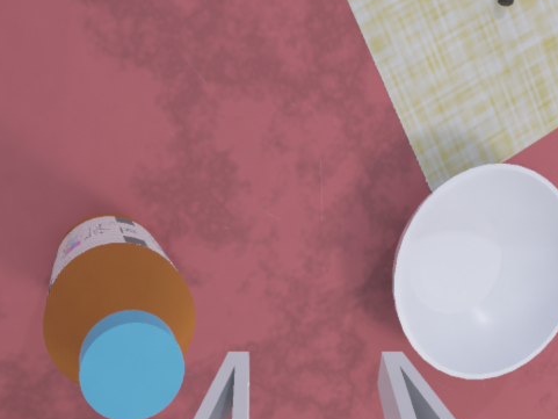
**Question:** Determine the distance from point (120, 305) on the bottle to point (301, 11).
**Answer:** 0.218 meters

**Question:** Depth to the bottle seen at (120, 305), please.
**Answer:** 0.184 meters

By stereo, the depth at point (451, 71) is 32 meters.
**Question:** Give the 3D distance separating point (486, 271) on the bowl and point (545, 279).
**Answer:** 0.036 meters

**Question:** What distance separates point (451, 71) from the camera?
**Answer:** About 0.371 meters, going by the photo. Is 32 meters a typo?

